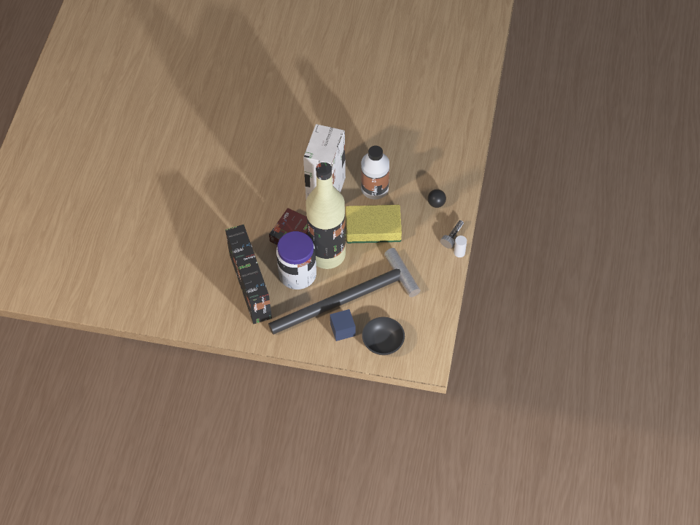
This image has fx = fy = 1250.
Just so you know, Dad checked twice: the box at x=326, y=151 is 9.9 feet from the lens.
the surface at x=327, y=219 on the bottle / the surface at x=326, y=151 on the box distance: 0.7 feet
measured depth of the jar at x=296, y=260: 9.6 feet
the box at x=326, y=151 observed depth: 9.9 feet
